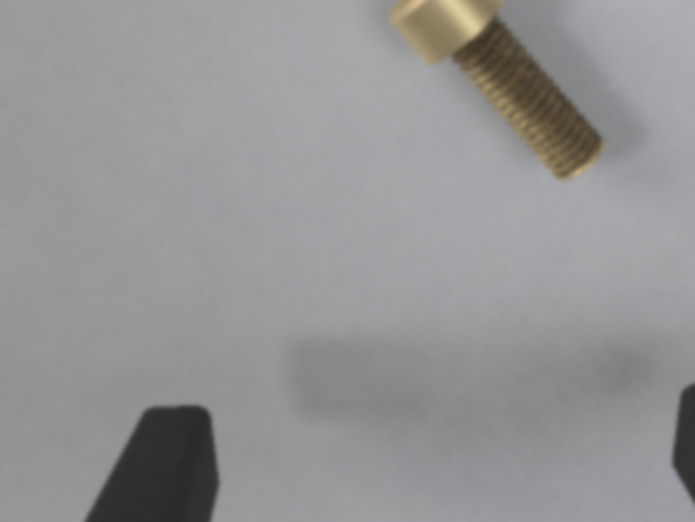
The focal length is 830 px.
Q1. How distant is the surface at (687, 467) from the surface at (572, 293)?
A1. 2.8cm

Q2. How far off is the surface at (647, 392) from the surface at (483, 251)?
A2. 3.6cm

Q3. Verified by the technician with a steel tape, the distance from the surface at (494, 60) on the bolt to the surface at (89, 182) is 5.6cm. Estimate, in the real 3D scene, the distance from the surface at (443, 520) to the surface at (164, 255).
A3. 6.3cm

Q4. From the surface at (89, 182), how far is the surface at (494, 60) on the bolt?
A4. 5.6cm

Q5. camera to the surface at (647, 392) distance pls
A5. 12.6cm

